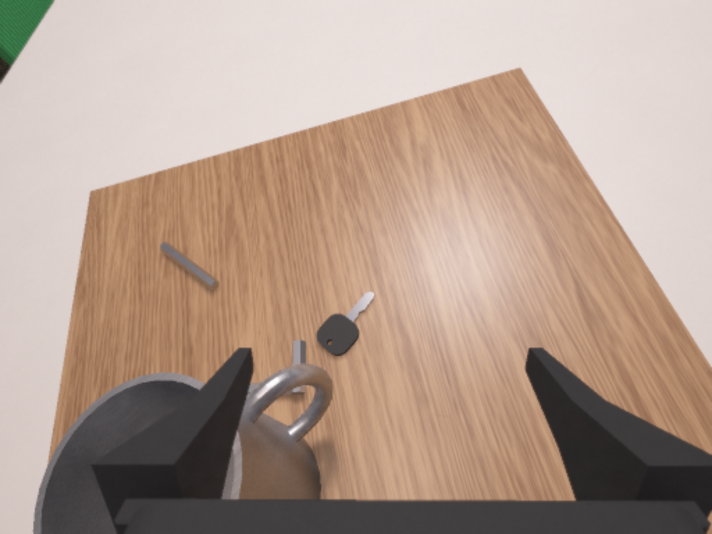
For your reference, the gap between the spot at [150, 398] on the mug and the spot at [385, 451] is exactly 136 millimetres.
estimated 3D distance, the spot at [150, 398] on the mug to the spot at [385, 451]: 136 millimetres.
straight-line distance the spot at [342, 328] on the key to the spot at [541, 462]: 141 millimetres.
